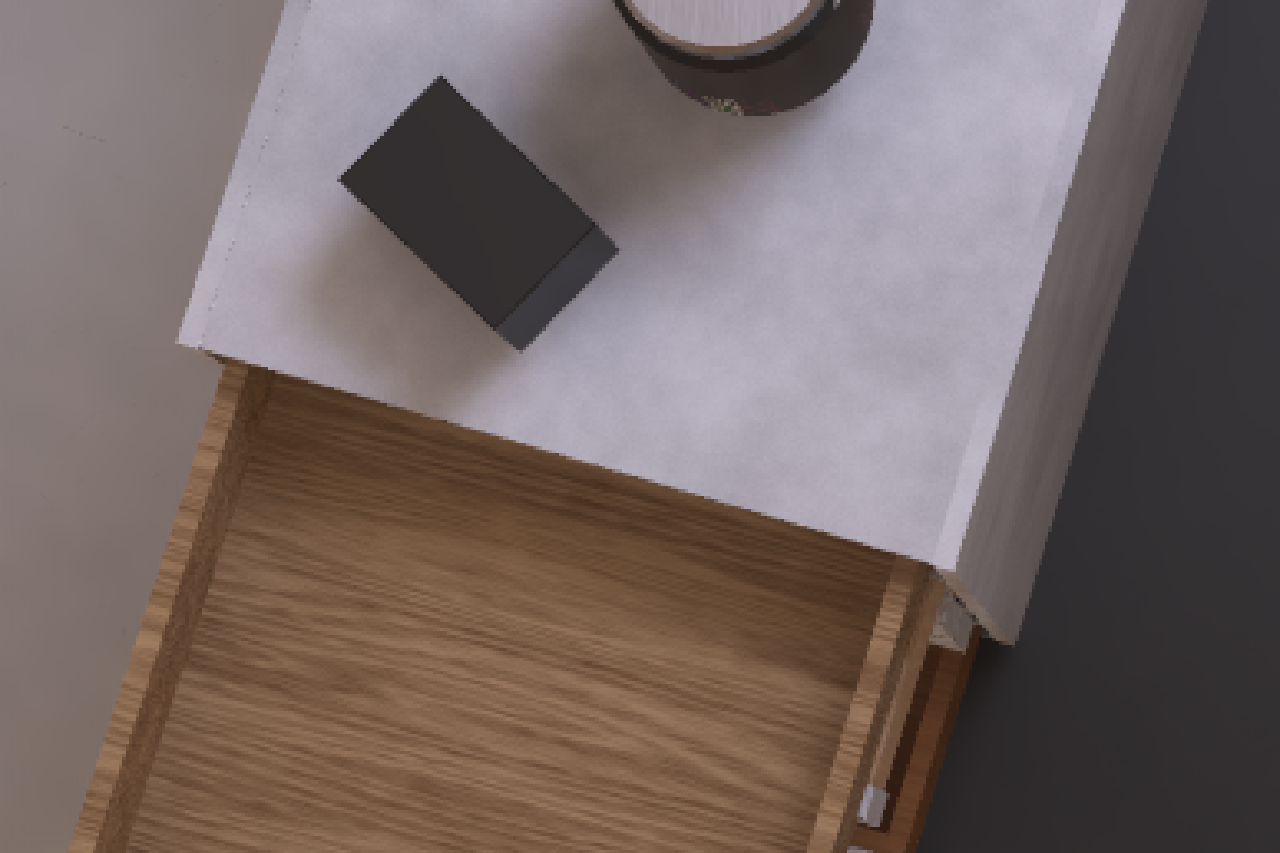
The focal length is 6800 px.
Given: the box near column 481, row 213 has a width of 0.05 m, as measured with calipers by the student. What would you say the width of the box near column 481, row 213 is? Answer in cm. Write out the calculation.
Actual span = 5.0 cm (given)
Answer: 5.0 cm
